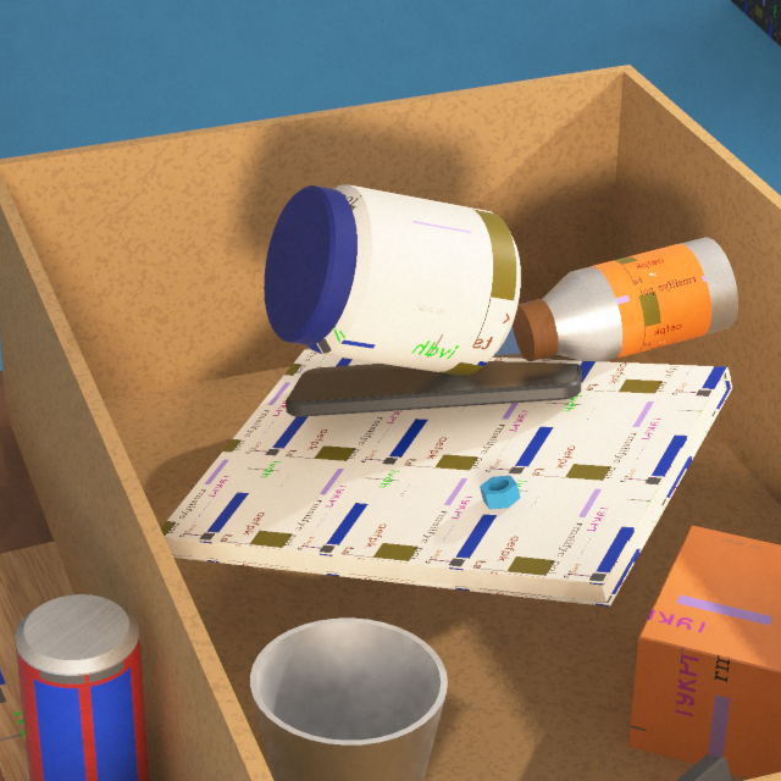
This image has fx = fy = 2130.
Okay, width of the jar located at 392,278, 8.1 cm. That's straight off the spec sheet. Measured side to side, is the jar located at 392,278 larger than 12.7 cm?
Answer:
nope
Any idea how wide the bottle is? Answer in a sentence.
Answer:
The bottle has a width of 4.6 cm.
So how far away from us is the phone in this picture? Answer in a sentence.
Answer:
The phone sits 105.7 cm from the camera.
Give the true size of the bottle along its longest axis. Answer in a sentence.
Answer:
The span of the bottle along its longest direction is 11.2 cm.
